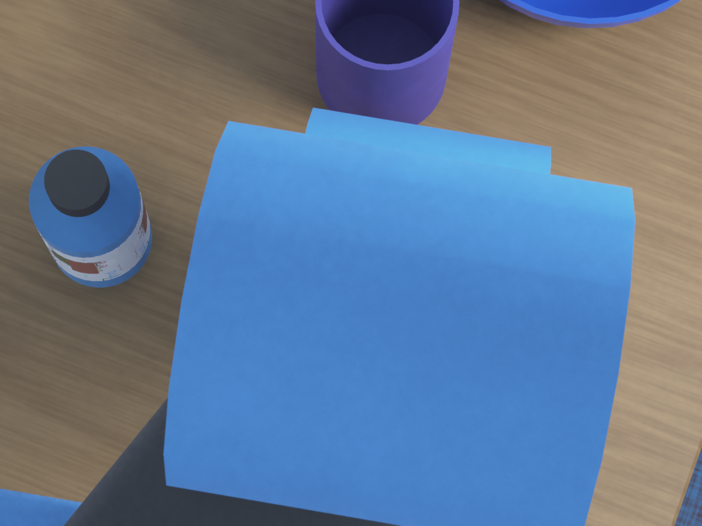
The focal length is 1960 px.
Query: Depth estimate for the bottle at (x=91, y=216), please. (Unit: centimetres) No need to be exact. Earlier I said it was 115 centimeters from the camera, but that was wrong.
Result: 95
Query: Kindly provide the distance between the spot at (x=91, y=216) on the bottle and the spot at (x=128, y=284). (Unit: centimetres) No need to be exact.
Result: 10
